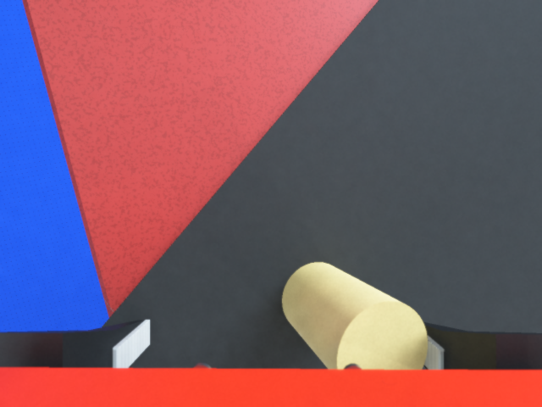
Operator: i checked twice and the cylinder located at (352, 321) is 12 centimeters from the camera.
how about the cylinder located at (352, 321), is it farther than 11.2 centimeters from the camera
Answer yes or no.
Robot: yes
